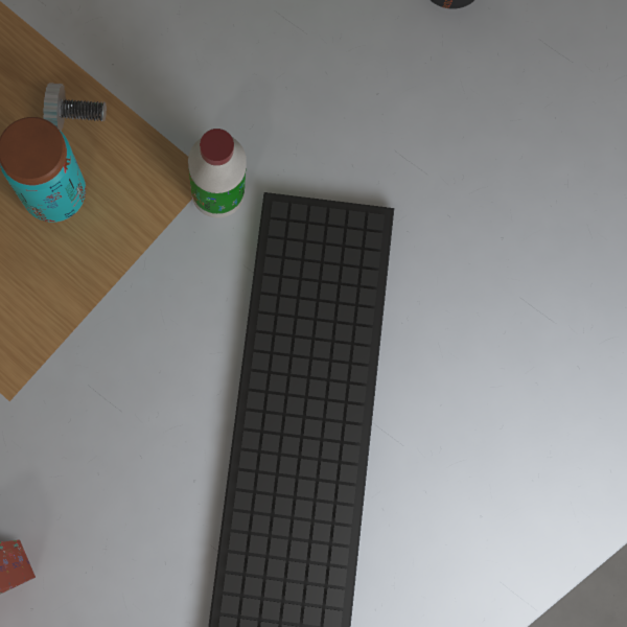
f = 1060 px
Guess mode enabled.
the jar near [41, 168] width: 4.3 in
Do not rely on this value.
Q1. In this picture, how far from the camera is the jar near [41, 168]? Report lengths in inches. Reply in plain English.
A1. Estimated at 37 in.

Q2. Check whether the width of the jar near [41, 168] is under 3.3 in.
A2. yep

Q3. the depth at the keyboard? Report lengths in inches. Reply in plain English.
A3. Maybe 39.9 in.

